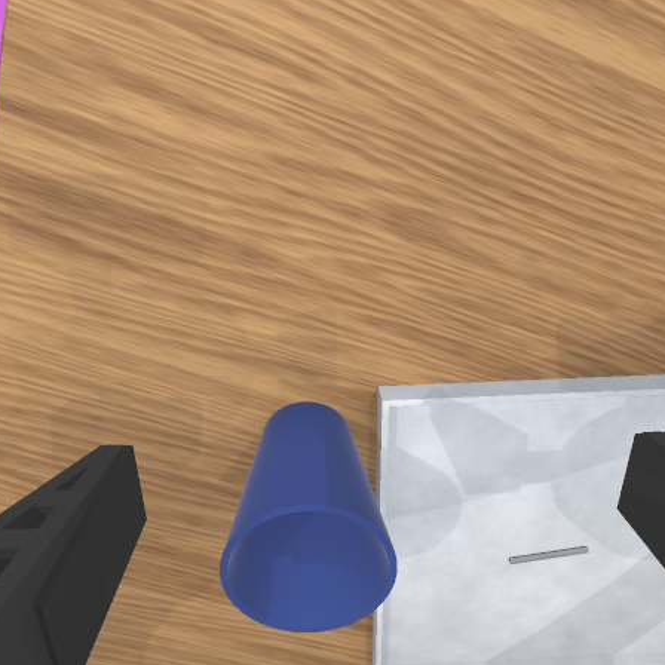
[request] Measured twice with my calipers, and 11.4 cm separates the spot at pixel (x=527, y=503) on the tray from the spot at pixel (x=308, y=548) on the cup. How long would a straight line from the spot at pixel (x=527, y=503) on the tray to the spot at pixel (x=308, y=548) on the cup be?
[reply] 11.4 cm
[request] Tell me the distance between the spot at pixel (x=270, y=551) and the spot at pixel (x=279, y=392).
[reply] 6.1 cm
